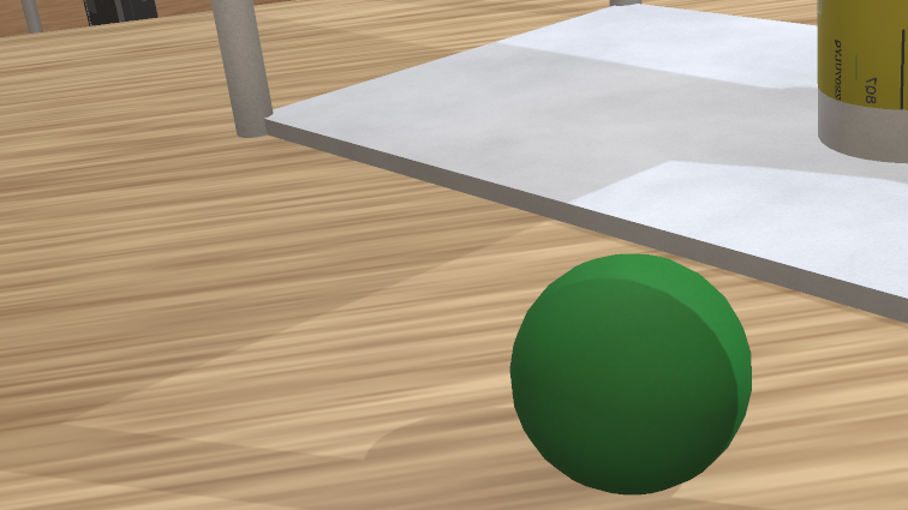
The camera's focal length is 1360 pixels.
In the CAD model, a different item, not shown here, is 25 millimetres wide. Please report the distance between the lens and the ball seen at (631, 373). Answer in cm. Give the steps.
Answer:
Real size ~ 4.1 cm
Edge pixels: (523, 320), (738, 428)
Size in pixels = sqrt((738 - 523)**2 + (428 - 320)**2) = 241 px
Depth = focal length * real size / size in pixels = 1360 * 4.1 / 241 = 23.1 cm
